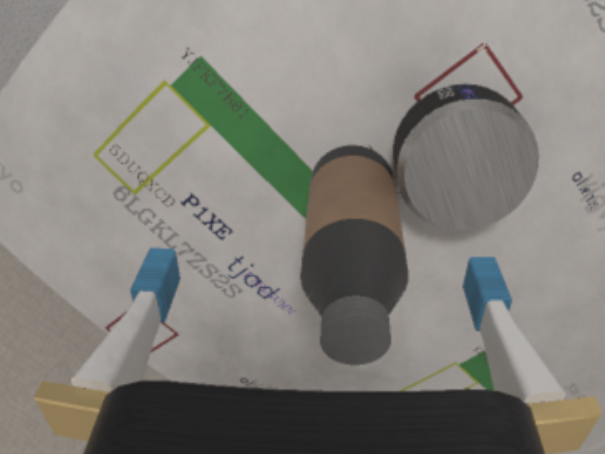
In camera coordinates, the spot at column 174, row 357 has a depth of 442 millimetres.
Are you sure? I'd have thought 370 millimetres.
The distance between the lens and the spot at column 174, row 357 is 442 millimetres.
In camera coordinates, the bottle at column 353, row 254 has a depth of 234 millimetres.
